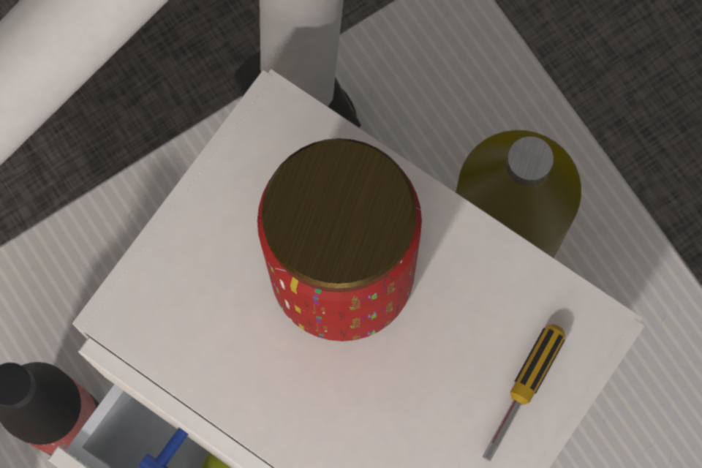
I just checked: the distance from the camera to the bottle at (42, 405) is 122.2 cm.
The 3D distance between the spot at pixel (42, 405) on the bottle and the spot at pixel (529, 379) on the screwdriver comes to 40.5 cm.
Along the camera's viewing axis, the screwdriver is 101.6 cm out.
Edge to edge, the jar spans 9.2 cm.
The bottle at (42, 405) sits 122.2 cm from the camera.
